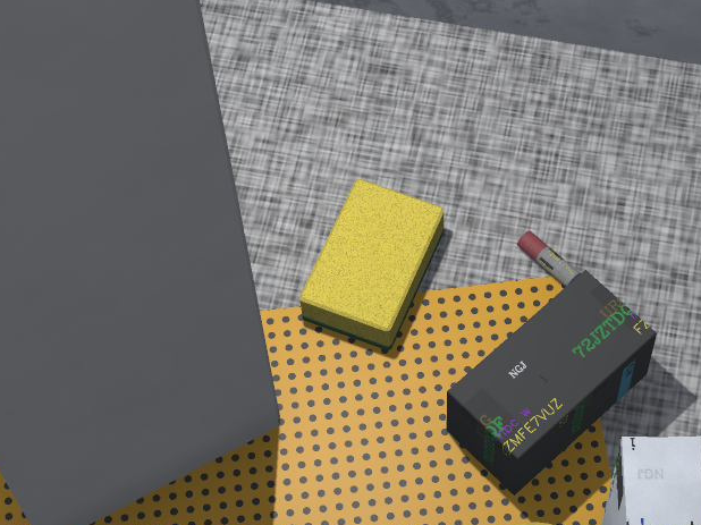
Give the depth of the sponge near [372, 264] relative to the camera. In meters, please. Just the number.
1.309
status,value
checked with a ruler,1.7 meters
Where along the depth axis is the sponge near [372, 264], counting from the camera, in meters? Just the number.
1.7
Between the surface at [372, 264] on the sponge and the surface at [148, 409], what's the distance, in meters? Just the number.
0.287
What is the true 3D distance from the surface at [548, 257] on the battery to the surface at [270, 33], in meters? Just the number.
0.381
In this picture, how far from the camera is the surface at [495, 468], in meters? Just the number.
1.628
